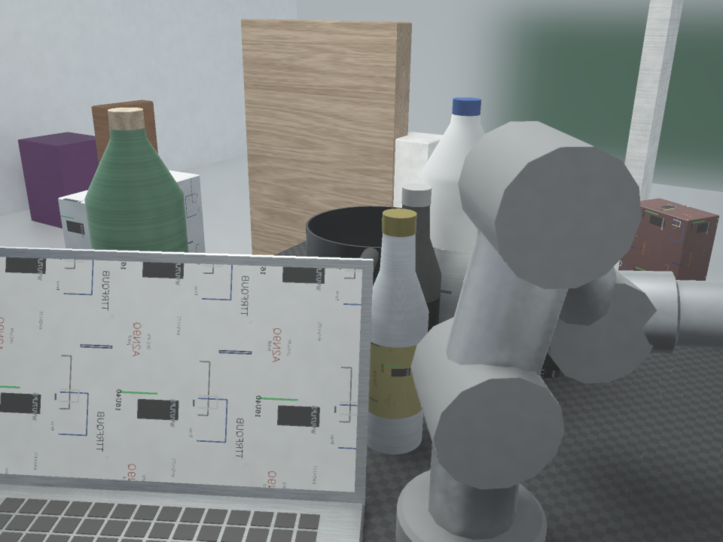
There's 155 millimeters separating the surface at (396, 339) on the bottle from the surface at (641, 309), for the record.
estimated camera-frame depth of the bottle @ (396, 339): 451 millimeters
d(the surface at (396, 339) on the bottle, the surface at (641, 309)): 155 millimeters
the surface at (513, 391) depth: 325 millimeters
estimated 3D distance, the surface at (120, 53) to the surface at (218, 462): 3299 millimeters
